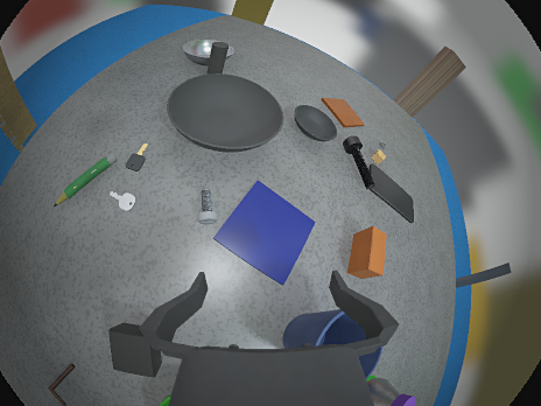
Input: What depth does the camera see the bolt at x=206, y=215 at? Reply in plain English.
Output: Seen from the camera, the bolt at x=206, y=215 lies at a depth of 0.203 m.
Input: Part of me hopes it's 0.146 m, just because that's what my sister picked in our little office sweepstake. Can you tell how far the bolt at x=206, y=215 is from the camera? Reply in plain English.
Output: The distance between the lens and the bolt at x=206, y=215 is 0.203 m.
